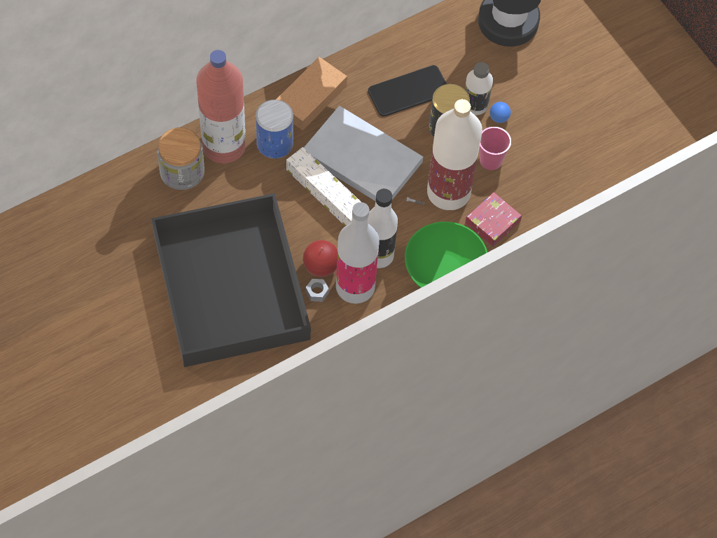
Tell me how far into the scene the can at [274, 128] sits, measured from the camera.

3.34 meters

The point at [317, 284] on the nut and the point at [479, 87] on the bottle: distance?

0.52 meters

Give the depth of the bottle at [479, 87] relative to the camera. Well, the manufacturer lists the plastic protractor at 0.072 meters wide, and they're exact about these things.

3.42 meters

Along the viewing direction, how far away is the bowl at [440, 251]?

3.35 meters

